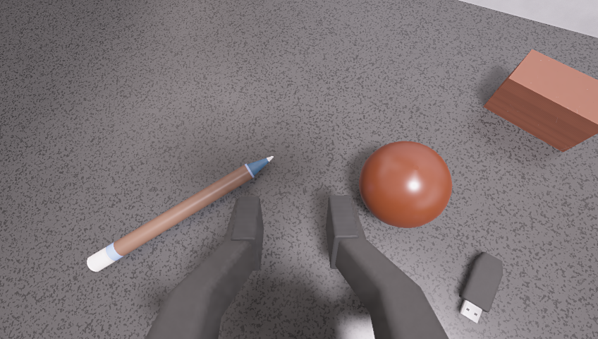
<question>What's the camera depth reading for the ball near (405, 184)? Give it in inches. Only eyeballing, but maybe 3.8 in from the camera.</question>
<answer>4.6</answer>
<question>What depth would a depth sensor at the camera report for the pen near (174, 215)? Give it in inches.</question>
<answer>6.1</answer>
